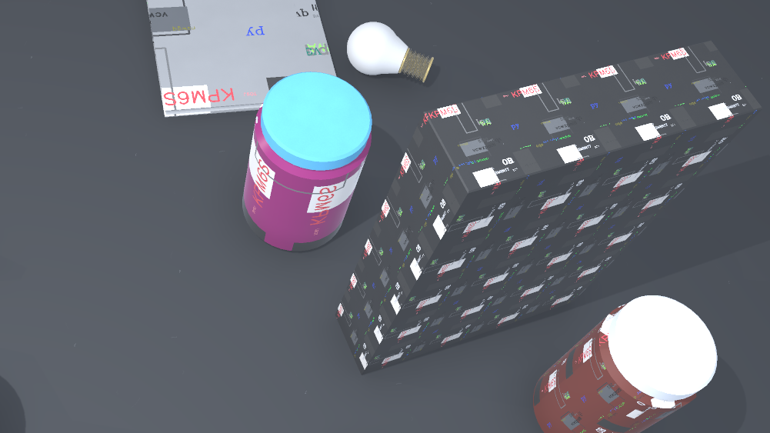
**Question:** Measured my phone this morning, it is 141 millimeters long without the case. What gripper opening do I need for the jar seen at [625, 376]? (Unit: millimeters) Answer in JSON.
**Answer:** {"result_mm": 73}

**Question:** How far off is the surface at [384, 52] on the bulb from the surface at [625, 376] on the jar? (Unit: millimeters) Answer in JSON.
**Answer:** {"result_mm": 369}

